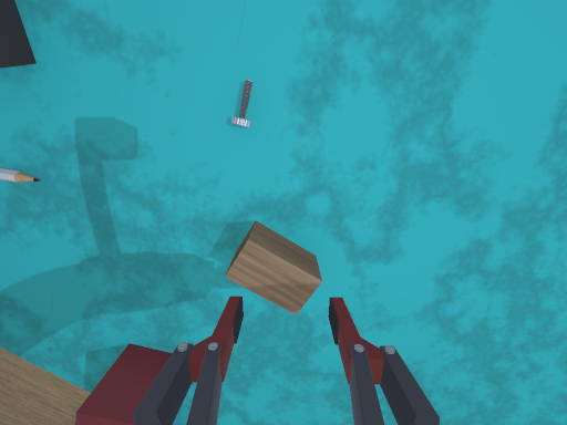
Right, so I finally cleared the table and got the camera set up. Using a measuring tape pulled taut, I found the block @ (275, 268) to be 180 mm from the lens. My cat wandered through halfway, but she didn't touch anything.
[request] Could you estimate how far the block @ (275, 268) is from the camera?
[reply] 180 mm, going by the figure you gave.
